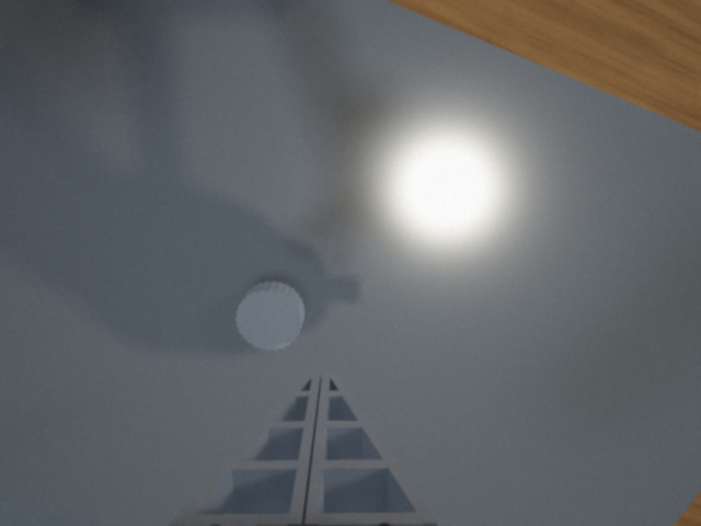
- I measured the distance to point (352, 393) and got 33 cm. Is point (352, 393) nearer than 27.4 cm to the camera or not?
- no
